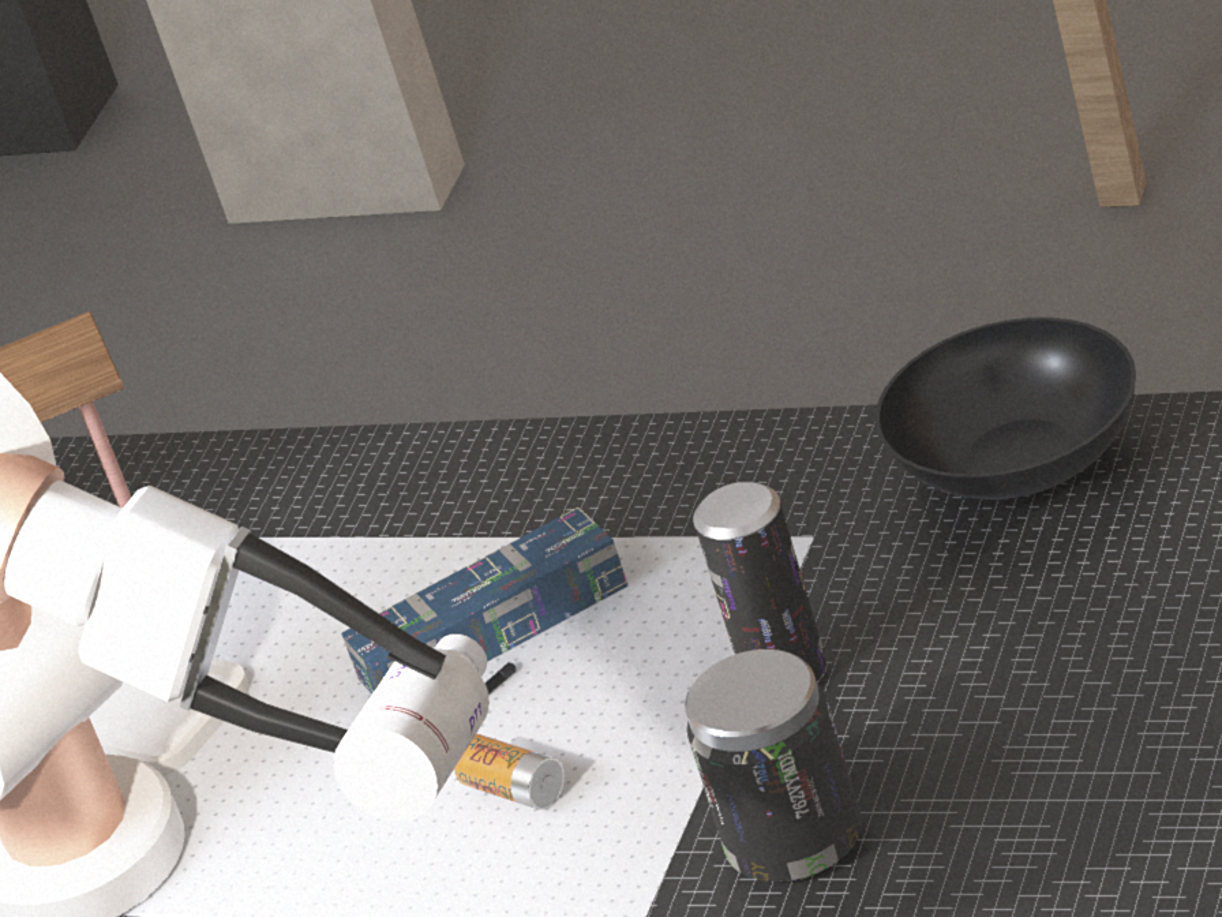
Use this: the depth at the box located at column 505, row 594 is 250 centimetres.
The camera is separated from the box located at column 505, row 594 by 250 centimetres.
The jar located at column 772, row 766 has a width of 8 centimetres.
